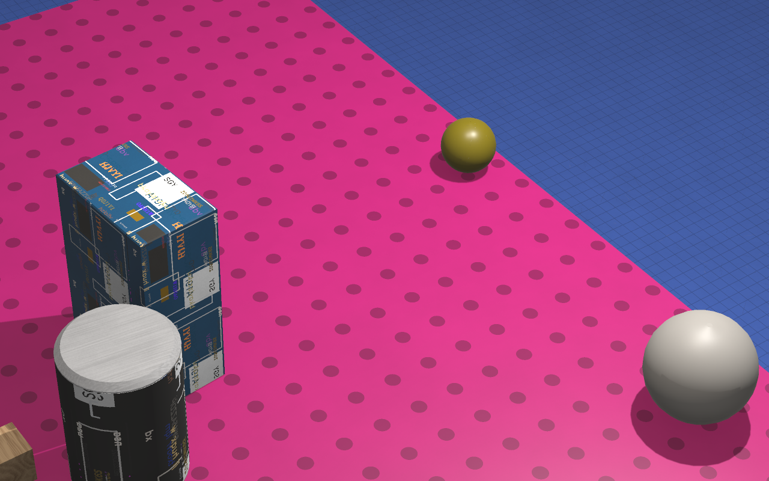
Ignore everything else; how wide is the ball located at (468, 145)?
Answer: Maybe 42 millimeters.
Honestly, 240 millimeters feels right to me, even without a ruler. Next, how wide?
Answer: That'd be about 42 millimeters.
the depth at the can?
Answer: Its depth is about 916 millimeters.
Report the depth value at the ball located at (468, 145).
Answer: Approximately 1224 millimeters.
